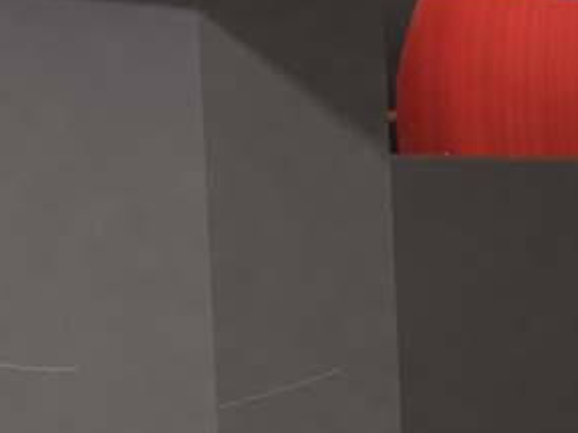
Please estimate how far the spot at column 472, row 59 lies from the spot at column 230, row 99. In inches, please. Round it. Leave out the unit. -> 16
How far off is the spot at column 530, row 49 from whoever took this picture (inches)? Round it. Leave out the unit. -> 37
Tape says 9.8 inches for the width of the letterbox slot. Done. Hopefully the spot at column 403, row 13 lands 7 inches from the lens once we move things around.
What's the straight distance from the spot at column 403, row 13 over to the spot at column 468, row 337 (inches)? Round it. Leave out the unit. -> 12
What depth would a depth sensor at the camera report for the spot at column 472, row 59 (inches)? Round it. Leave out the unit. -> 37
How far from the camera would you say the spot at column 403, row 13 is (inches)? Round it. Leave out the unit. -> 44
